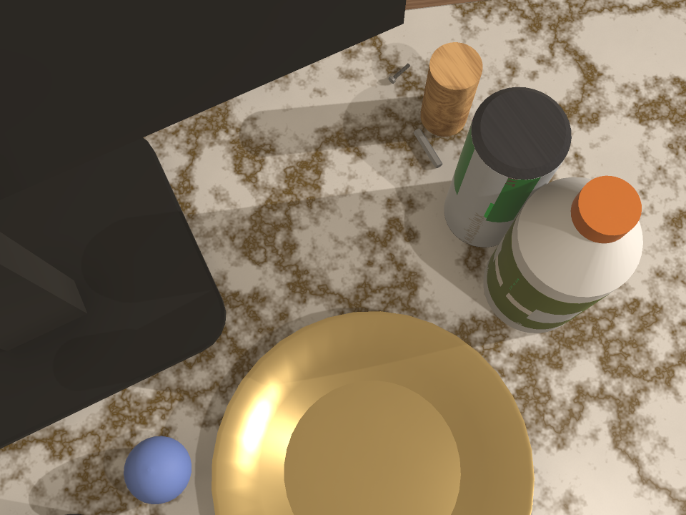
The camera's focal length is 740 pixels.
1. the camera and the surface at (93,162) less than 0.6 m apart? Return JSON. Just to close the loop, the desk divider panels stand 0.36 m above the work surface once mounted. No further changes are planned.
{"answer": true}
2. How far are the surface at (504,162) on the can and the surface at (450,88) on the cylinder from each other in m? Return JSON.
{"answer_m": 0.1}
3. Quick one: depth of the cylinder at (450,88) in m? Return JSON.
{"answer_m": 0.47}
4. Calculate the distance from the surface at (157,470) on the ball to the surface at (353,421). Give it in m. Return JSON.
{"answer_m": 0.12}
